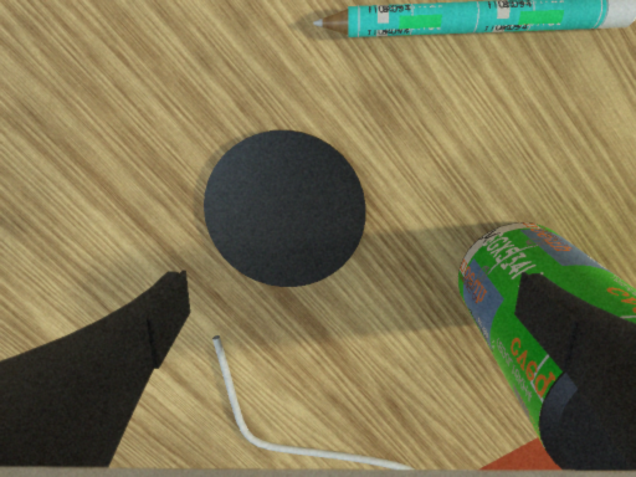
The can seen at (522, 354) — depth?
Close to 169 mm.
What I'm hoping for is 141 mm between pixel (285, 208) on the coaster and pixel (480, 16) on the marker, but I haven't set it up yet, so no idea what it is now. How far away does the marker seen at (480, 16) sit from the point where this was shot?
I'd say 202 mm.
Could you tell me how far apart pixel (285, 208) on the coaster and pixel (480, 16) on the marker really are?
About 136 mm.
